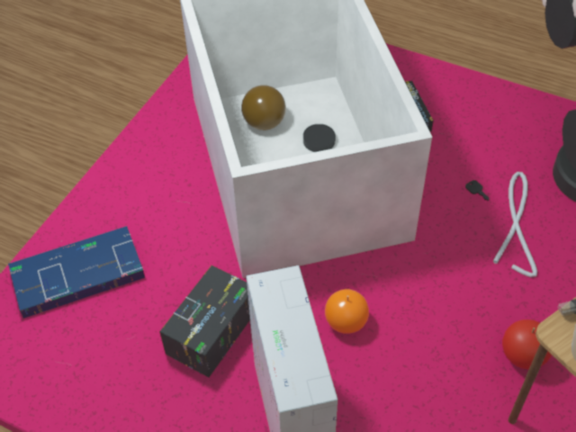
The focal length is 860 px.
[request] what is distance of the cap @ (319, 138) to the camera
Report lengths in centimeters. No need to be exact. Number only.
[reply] 138
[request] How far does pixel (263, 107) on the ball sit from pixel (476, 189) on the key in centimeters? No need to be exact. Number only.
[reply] 36
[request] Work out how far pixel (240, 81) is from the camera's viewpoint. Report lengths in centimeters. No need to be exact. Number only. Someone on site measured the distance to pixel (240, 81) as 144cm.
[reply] 144
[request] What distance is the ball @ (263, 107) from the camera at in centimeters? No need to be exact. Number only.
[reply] 136
